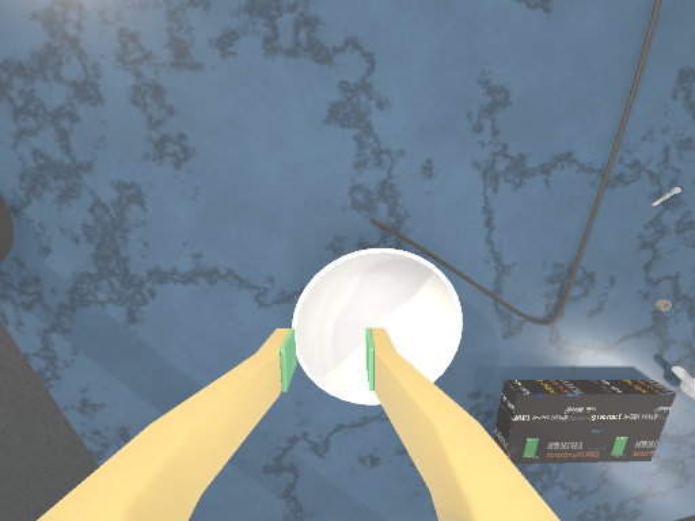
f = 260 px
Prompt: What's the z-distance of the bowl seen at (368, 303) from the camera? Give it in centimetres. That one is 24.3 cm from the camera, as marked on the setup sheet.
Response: 24.3

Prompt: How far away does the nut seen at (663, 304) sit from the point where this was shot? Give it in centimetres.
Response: 25.8

